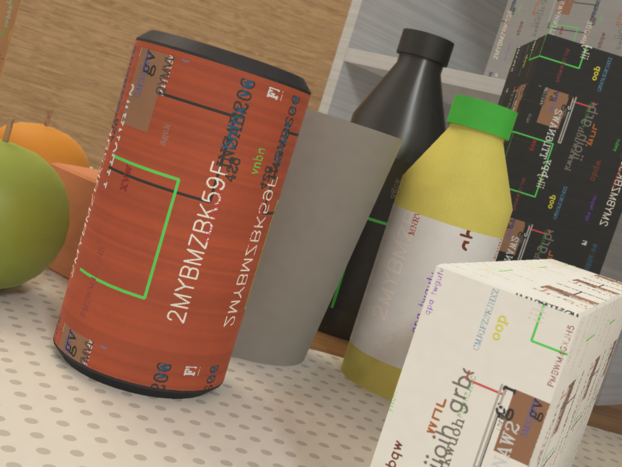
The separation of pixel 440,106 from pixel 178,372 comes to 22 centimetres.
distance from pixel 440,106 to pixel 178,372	22 centimetres.
